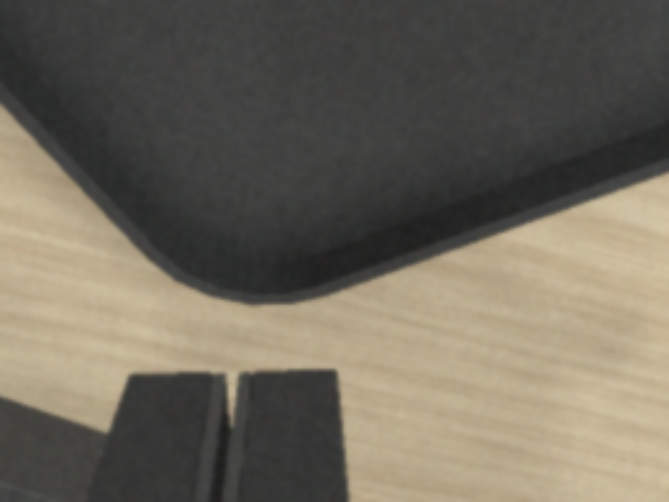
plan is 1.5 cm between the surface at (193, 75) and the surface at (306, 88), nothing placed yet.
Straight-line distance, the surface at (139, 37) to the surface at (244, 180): 5.2 cm.
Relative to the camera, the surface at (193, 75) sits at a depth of 29.2 cm.
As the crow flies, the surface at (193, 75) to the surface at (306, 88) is 2.8 cm.
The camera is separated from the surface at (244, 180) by 31.7 cm.
